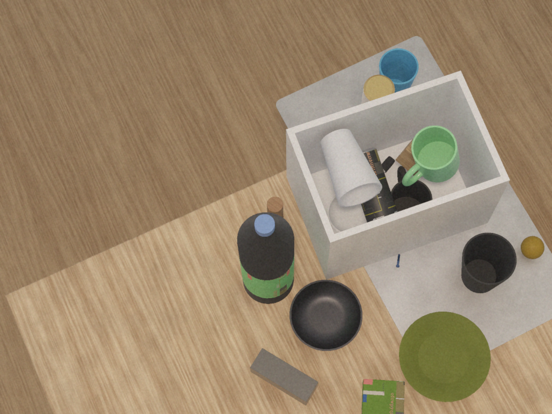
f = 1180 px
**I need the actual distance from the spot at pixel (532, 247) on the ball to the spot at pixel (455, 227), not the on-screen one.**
13 centimeters

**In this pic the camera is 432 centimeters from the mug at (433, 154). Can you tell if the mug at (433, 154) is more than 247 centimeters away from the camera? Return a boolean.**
true

